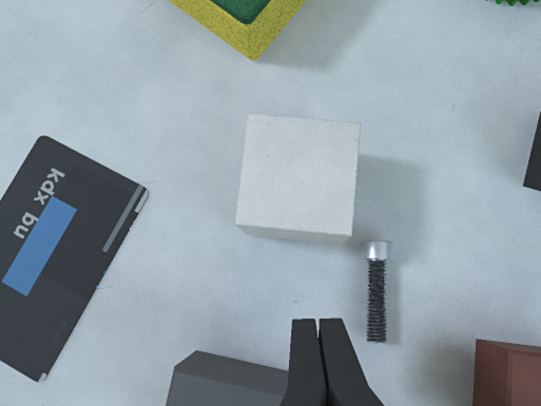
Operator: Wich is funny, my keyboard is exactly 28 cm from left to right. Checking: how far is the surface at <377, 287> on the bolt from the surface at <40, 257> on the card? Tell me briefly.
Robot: 13.3 cm
